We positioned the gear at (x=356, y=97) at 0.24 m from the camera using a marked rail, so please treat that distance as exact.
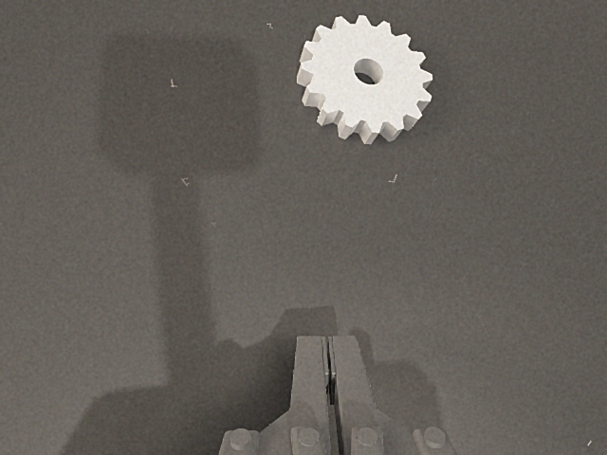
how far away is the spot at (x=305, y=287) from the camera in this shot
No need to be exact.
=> 0.22 m
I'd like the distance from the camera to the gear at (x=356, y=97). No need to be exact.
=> 0.24 m
